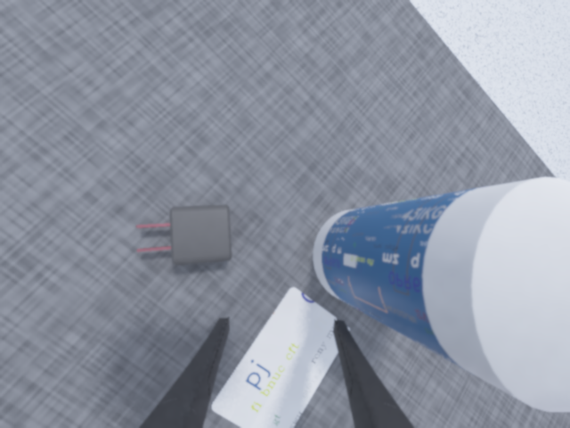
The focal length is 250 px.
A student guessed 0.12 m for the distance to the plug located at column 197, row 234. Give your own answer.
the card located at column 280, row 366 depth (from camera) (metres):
0.16
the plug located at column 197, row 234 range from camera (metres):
0.132
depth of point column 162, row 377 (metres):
0.143
